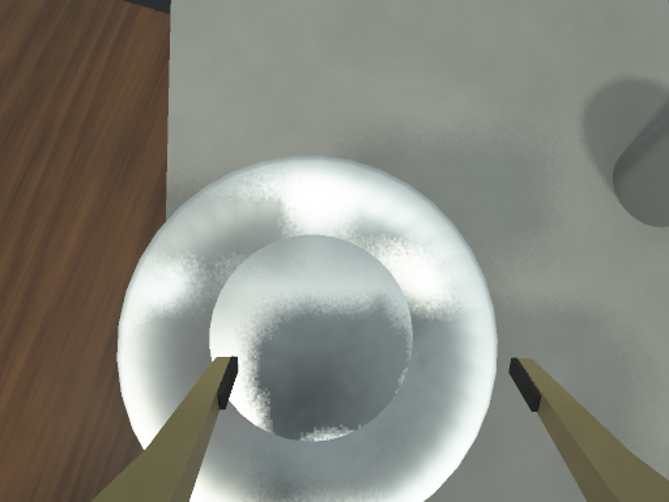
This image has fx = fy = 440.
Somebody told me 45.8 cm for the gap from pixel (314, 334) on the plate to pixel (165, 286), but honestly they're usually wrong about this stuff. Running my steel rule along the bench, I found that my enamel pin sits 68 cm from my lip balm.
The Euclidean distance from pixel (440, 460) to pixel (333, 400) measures 5.7 cm.
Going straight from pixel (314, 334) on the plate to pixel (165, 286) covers 7.7 cm.
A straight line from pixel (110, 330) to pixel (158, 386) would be 4.2 cm long.
